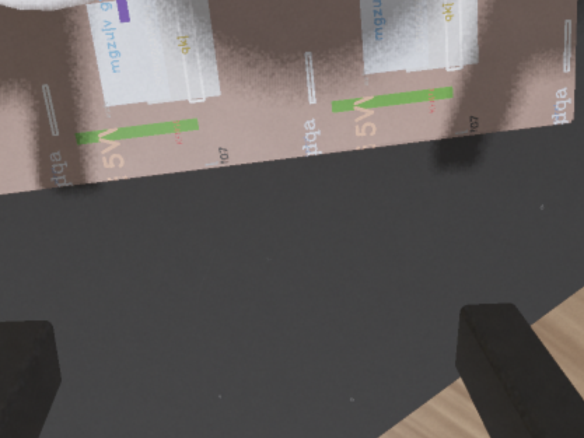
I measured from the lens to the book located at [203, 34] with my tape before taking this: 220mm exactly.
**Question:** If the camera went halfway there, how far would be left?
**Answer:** 110mm

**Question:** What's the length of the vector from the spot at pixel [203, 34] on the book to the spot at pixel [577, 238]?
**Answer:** approx. 167mm

